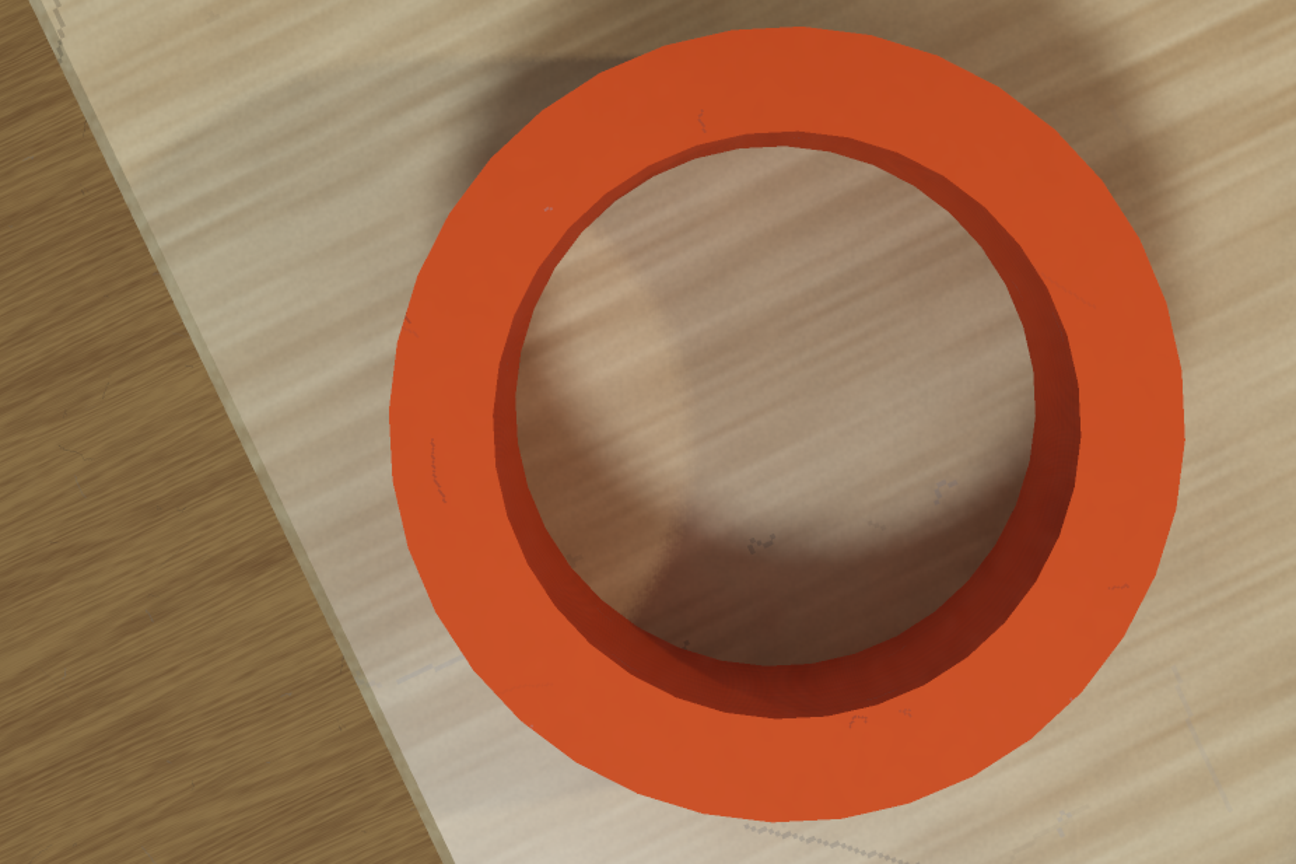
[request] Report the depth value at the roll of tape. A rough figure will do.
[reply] Somewhere near 37 centimeters.
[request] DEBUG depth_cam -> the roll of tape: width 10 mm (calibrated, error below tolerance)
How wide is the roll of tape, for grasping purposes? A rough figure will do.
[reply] 10 mm can't be right. It looks like about 10 centimeters.
